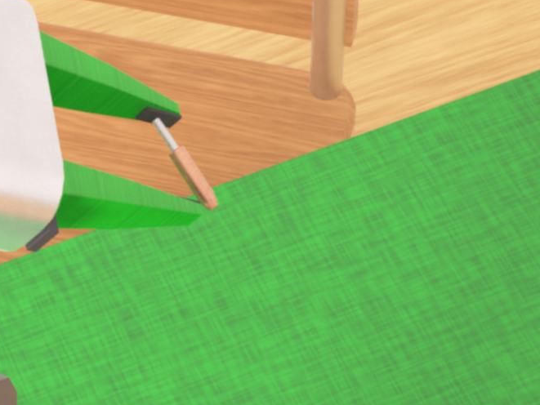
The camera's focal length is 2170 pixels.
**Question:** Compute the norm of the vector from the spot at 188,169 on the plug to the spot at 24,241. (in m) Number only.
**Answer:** 0.112

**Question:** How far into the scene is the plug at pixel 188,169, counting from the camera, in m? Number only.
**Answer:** 1.008

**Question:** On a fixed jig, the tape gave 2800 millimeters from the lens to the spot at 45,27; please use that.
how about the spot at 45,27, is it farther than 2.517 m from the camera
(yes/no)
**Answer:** yes

